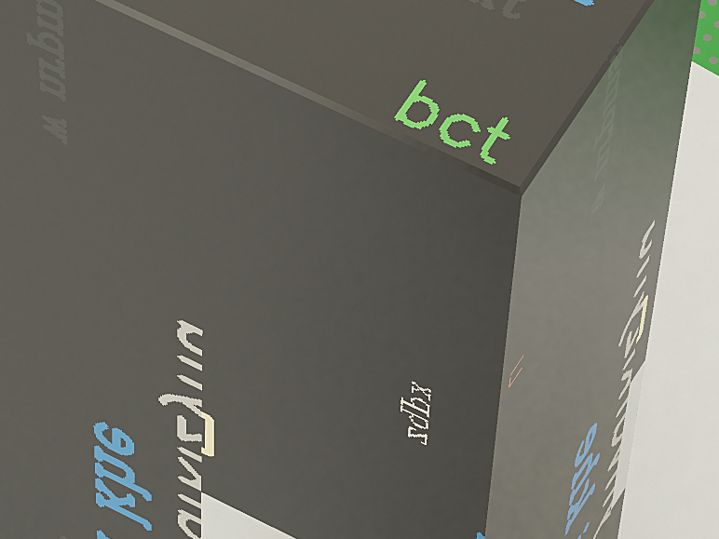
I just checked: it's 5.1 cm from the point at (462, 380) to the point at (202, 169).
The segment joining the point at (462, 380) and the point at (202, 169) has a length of 5.1 cm.
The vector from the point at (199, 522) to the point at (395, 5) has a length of 13.2 cm.
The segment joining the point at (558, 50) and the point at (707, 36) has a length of 133.3 cm.
